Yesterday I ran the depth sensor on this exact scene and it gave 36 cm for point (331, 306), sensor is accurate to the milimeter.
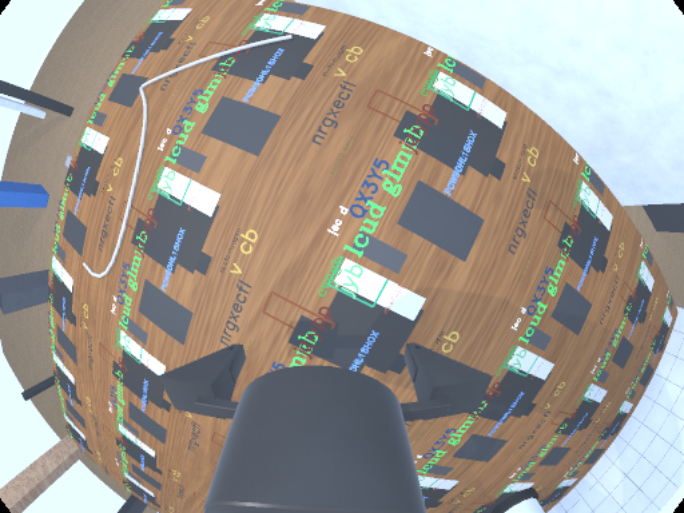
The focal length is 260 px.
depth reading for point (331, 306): 36 cm
